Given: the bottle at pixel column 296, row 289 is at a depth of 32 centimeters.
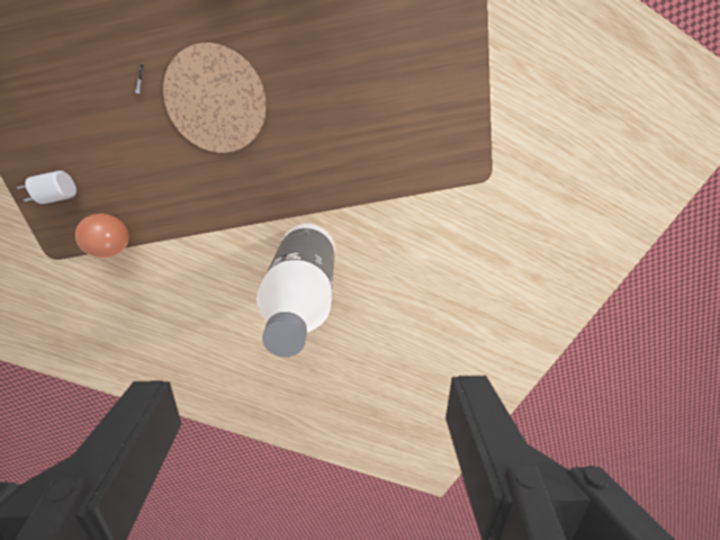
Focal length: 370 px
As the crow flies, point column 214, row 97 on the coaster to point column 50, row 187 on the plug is 21 centimeters.
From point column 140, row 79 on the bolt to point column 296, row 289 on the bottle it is 29 centimeters.
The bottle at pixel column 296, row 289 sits 32 centimeters from the camera.
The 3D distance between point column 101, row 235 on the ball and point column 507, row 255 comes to 48 centimeters.
